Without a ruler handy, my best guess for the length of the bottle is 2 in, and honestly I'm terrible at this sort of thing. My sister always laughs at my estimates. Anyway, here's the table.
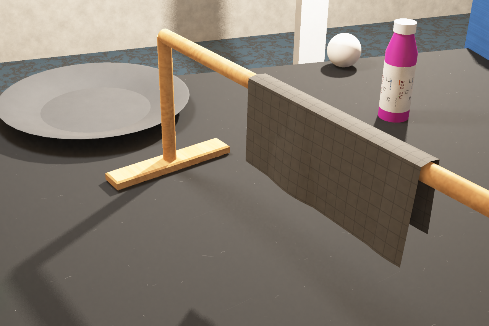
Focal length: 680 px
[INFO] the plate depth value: 39 in
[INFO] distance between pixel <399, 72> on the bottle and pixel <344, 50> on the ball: 8 in
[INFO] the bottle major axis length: 6 in
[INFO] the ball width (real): 2 in
